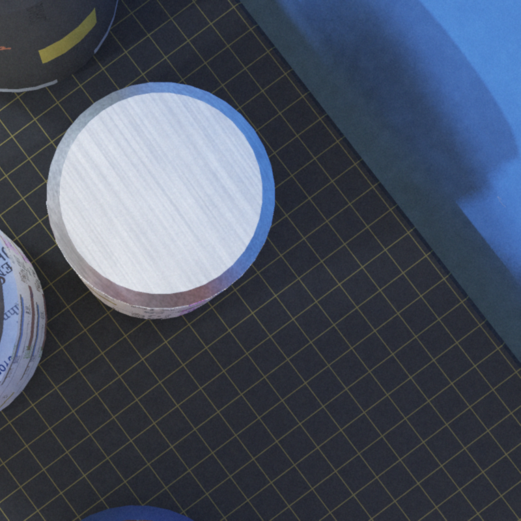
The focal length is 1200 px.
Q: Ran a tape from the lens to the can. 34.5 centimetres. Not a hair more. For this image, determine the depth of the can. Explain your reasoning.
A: Distance ≈ 34.5 cm, as given
Answer: 34.5 cm
